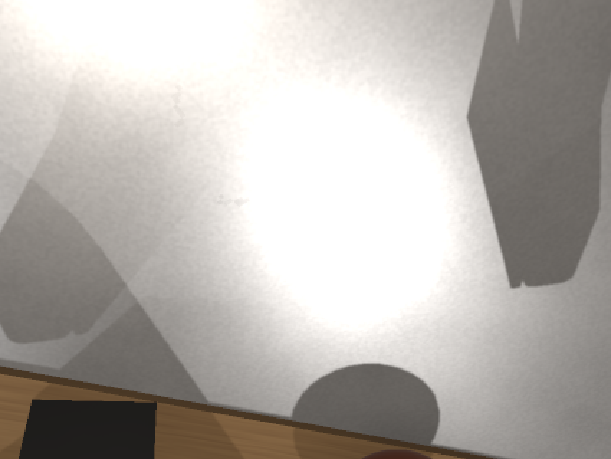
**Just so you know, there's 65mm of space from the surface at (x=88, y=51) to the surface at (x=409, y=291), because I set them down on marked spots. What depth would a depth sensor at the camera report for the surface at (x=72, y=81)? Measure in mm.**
roughly 87mm

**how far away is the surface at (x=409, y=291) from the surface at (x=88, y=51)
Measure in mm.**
65mm

